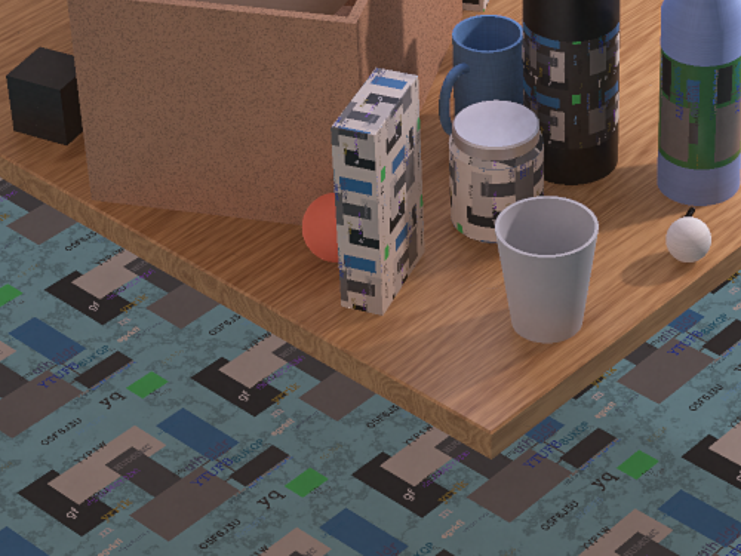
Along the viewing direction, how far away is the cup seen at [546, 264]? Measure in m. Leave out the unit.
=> 2.13
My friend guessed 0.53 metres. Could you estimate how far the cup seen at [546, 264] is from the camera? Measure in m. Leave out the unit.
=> 2.13
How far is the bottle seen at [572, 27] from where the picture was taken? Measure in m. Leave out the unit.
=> 2.29
